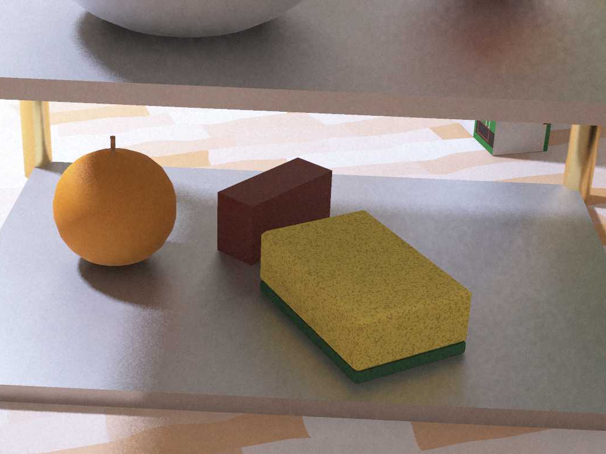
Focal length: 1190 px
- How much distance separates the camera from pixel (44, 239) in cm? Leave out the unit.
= 64
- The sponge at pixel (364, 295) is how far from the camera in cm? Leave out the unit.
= 53.4
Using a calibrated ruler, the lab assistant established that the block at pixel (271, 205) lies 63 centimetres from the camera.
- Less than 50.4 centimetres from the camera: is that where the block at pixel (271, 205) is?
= no
